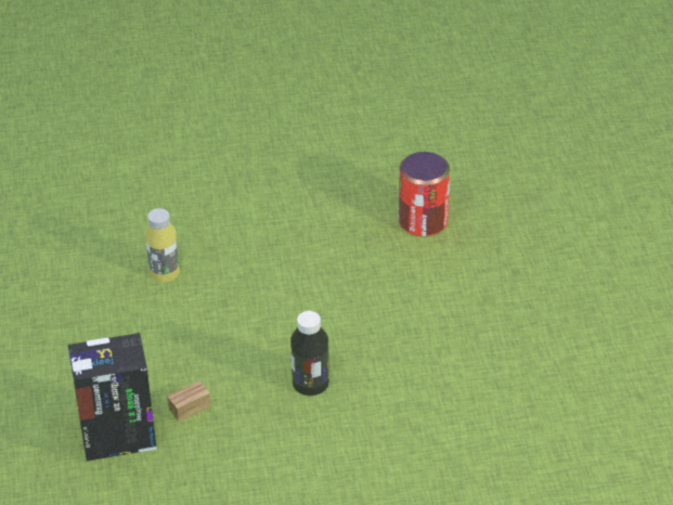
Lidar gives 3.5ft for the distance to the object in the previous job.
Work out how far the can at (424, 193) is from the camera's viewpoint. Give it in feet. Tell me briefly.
It's about 8.8ft away.
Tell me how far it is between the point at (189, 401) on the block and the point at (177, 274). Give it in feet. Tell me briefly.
Looks like 0.9ft.
